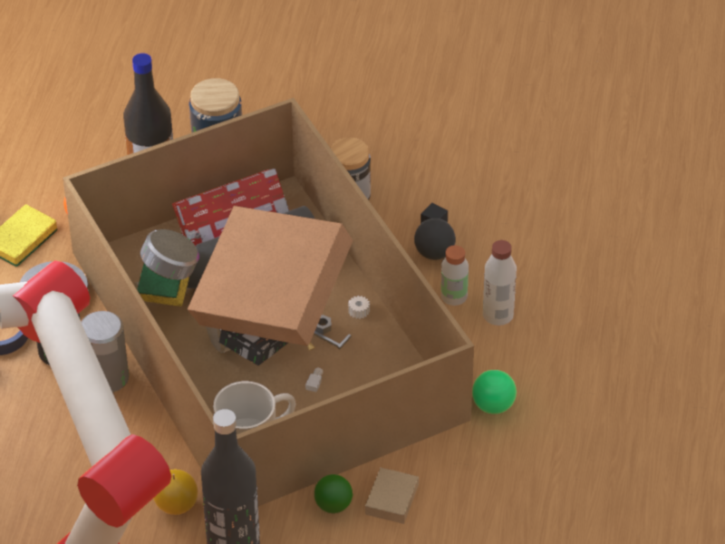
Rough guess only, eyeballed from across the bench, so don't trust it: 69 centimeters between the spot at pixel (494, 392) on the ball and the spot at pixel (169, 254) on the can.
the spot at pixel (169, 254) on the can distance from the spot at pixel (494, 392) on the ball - 53 centimeters
